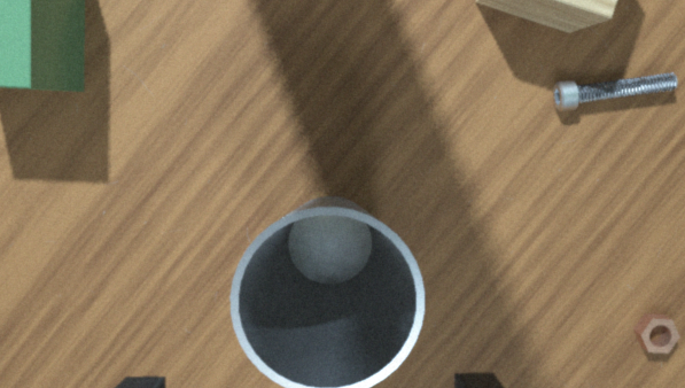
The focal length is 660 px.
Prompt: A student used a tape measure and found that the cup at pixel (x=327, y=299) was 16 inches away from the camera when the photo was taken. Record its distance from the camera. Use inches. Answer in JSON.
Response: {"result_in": 16}

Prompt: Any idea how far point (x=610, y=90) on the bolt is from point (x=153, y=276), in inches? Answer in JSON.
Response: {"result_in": 12.4}

